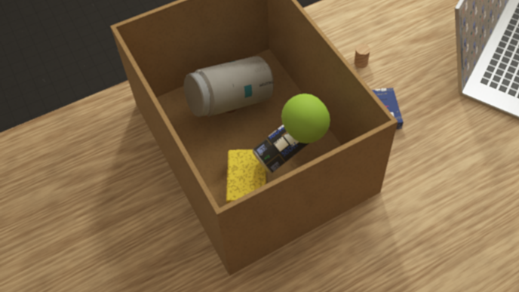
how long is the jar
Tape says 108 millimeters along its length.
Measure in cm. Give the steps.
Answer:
True size = 10.8 cm (as stated)
Answer: 10.8 cm
